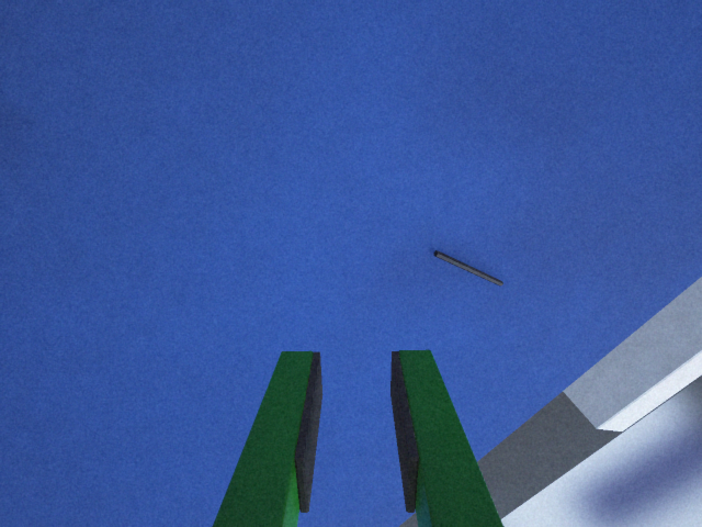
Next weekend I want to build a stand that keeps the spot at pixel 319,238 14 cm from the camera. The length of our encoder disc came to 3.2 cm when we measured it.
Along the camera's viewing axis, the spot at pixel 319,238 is 15 cm out.
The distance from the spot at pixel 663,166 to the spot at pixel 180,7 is 24 cm.
